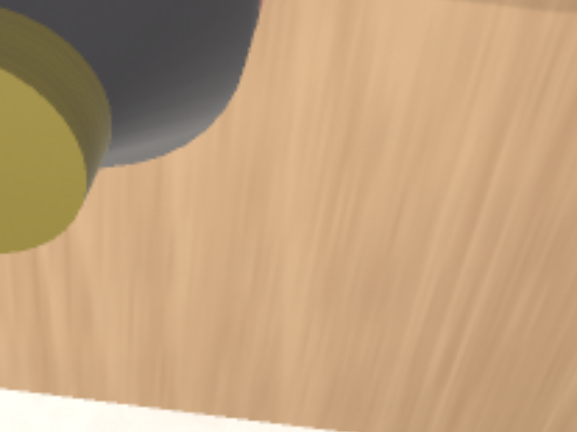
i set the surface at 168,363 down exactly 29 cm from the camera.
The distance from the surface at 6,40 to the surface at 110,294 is 18.6 cm.
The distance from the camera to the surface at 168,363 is 29 cm.
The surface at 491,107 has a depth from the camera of 22.3 cm.
